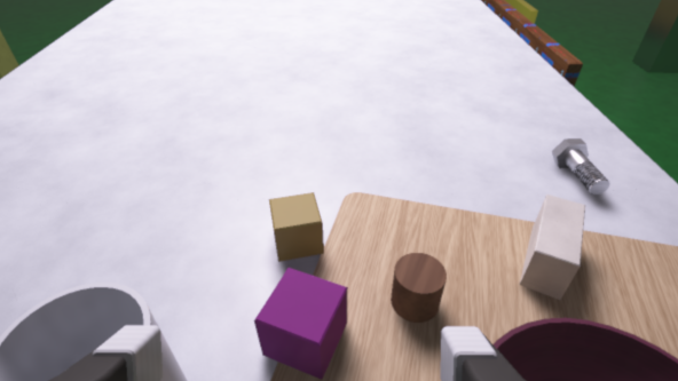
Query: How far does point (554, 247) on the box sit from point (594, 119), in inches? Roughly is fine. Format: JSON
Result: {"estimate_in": 12}
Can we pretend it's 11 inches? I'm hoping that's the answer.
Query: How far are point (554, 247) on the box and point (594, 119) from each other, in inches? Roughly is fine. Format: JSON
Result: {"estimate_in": 12}
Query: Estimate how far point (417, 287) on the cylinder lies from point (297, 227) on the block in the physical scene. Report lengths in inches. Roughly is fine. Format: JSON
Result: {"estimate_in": 4}
